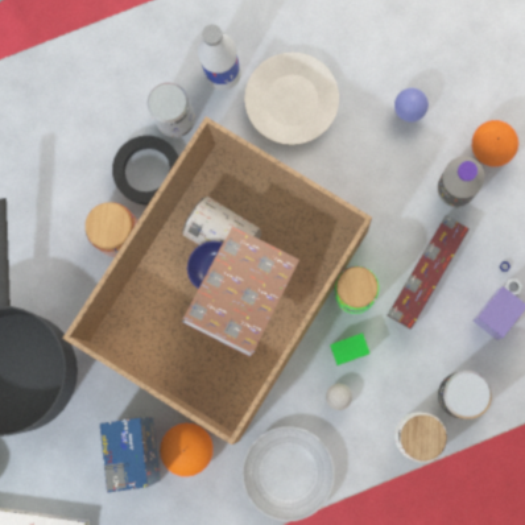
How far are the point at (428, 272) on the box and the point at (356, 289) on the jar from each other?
About 0.5 ft.
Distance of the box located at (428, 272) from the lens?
About 6.7 ft.
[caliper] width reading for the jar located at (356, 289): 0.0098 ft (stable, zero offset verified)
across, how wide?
About 0.2 ft, going by the photo. Is 0.0098 ft a typo?
